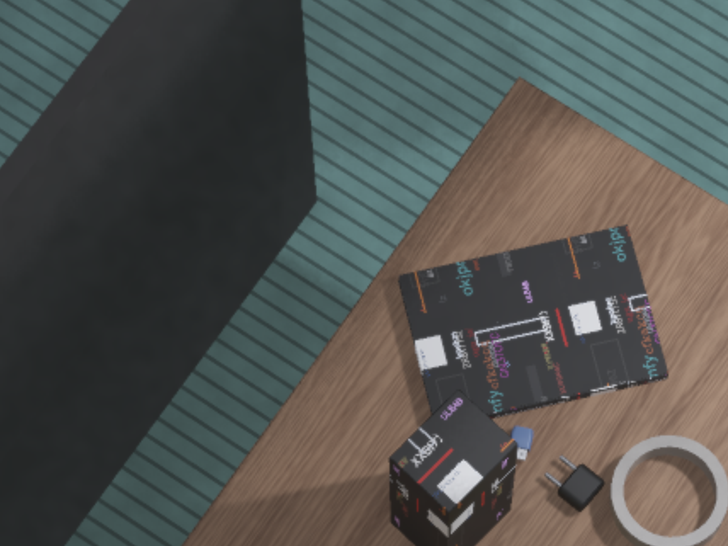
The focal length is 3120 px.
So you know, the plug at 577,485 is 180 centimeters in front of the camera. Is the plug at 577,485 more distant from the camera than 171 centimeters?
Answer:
Yes.
